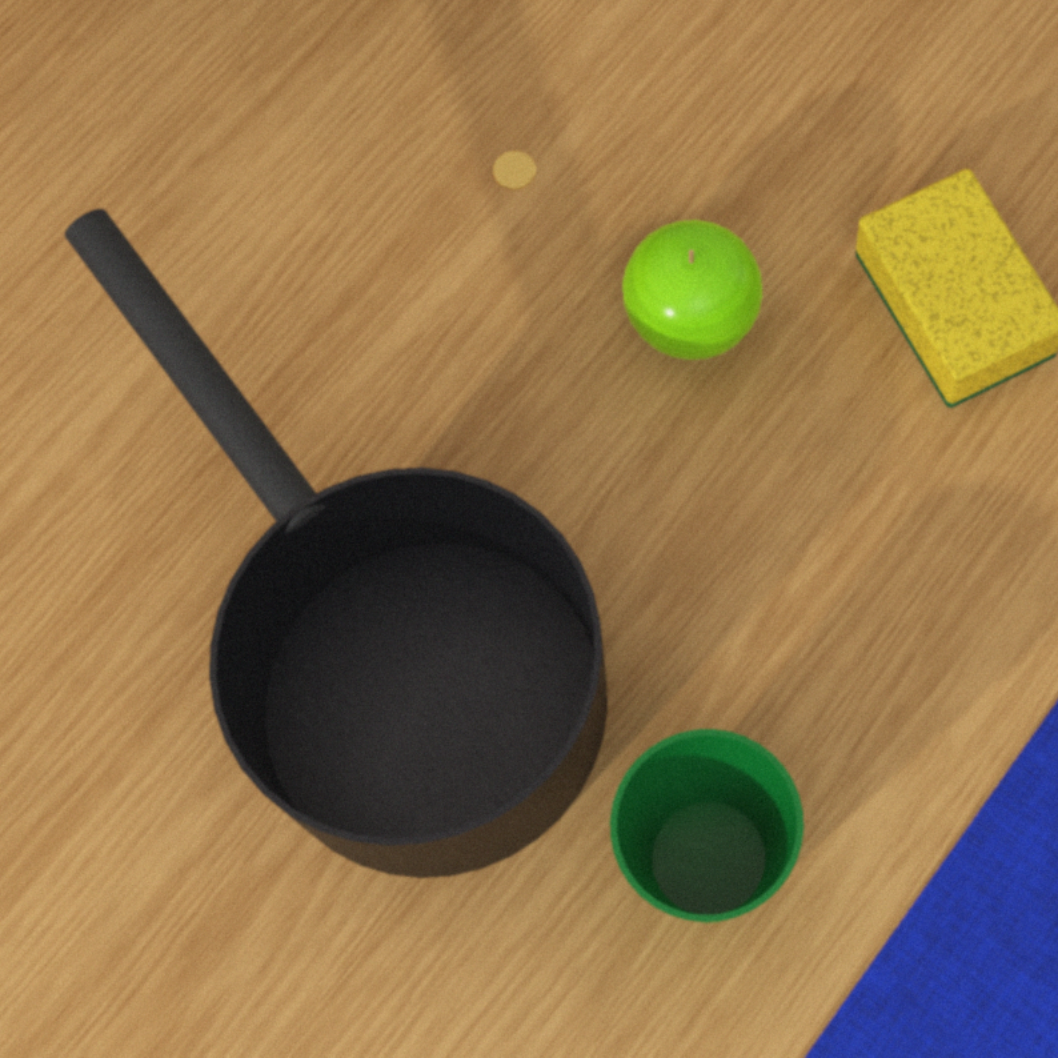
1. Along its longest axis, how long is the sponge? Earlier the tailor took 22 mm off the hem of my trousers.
105 mm
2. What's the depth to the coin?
1101 mm
